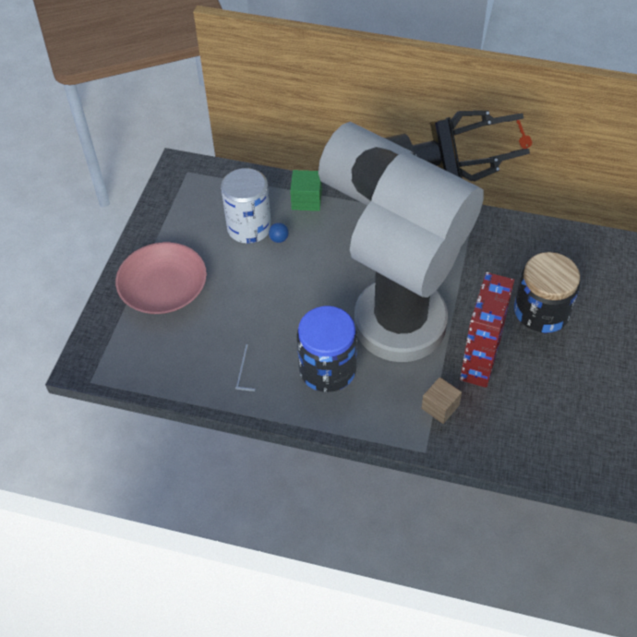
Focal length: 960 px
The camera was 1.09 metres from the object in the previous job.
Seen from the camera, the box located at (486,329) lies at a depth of 1.32 metres.
